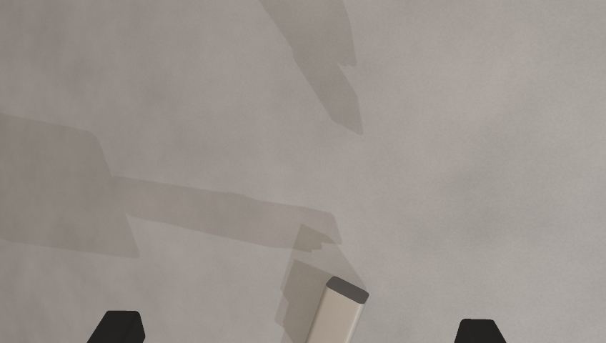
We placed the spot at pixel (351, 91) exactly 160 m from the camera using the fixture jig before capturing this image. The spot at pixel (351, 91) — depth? It looks closer to 155 millimetres, so I'd double-check that 160 m.
